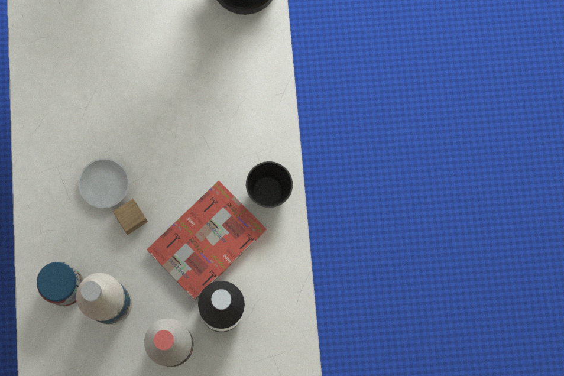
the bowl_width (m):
0.09
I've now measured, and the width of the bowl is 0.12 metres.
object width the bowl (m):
0.12
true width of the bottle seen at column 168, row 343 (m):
0.11
